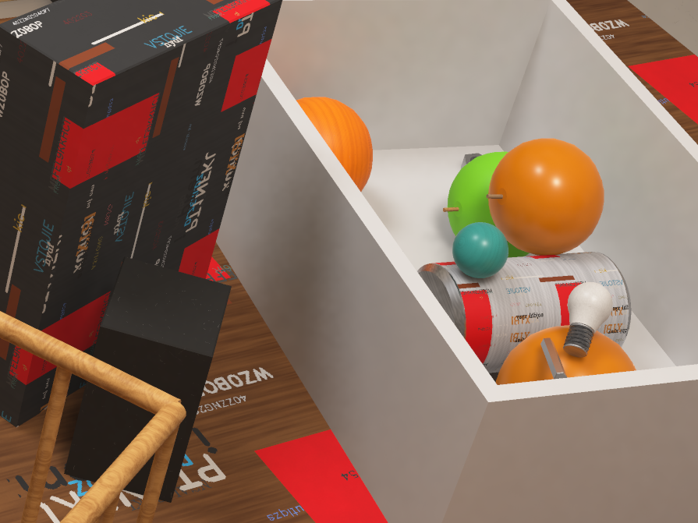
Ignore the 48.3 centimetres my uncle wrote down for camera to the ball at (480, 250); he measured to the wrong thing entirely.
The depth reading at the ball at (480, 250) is 119.9 centimetres.
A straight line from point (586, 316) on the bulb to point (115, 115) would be 28.5 centimetres long.
